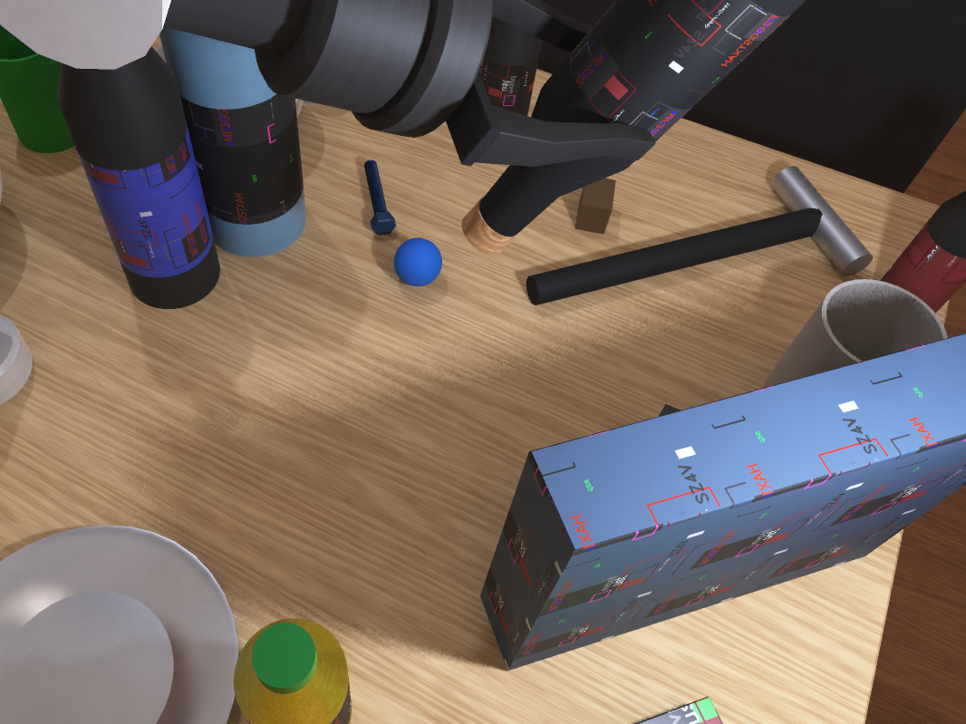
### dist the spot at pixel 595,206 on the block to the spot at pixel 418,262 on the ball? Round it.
17 cm

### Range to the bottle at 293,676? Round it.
38 cm

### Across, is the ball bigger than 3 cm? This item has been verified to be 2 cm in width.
no

